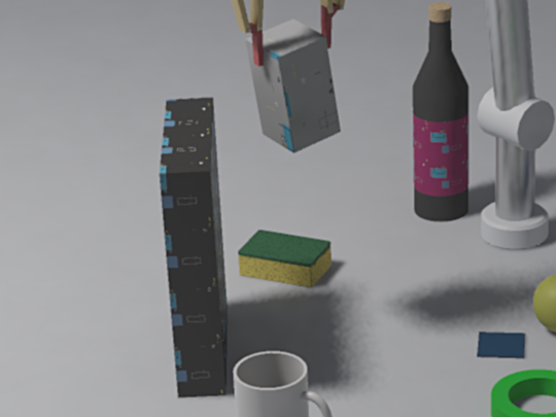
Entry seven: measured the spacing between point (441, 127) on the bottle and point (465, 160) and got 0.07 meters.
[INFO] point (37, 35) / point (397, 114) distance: 0.72 meters
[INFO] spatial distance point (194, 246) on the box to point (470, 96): 0.96 meters
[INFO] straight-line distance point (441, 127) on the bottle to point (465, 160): 0.07 meters
